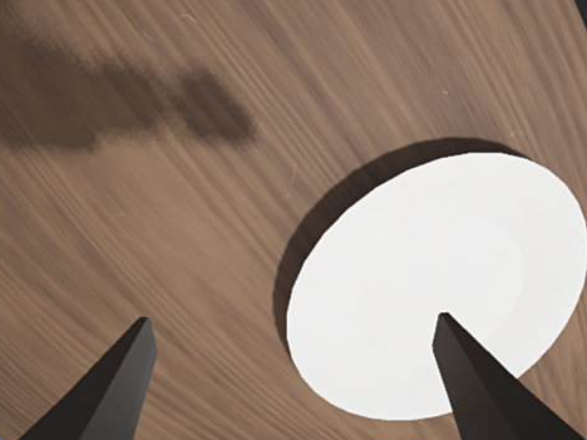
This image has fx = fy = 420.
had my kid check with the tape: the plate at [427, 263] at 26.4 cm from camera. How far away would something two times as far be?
That comes to 52.8 cm.
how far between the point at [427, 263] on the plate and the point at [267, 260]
It comes to 10.3 cm.
